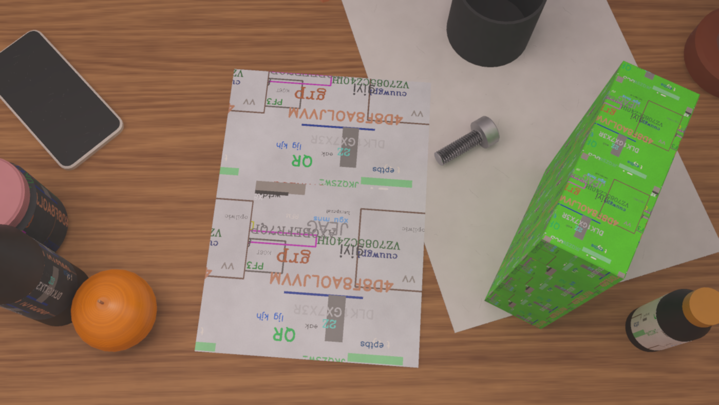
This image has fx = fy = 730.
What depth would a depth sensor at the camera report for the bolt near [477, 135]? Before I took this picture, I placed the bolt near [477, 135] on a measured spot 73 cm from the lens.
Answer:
That's 73 cm.
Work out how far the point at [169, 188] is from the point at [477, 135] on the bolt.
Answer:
31.5 cm
